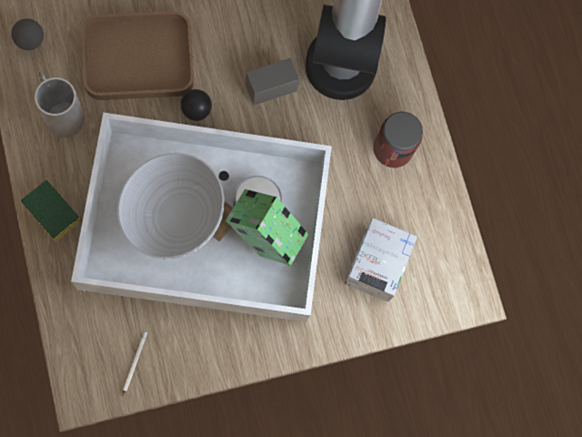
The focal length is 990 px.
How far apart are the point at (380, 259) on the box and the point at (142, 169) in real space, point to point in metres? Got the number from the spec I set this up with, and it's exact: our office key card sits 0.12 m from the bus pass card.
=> 0.43 m
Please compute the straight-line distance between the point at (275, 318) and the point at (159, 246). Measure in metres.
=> 0.24 m
